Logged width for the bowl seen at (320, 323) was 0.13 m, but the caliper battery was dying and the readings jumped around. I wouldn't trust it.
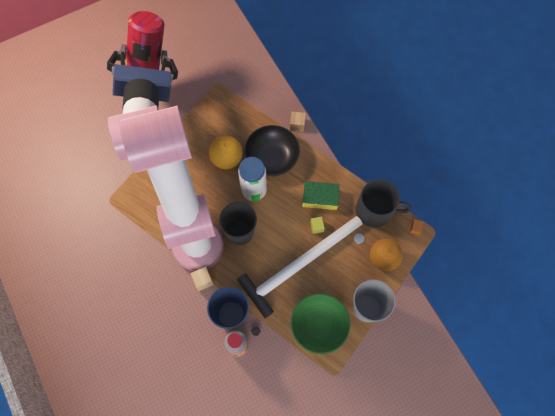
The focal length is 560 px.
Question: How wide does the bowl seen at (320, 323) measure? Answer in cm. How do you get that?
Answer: Distance ≈ 124.6 cm
Edge pixels: (290, 323), (350, 323)
Apparent span = 350 - 290 = 60 px
True span = distance × apparent span / focal length = 124.6 × 60 / 560 = 13.3 cm
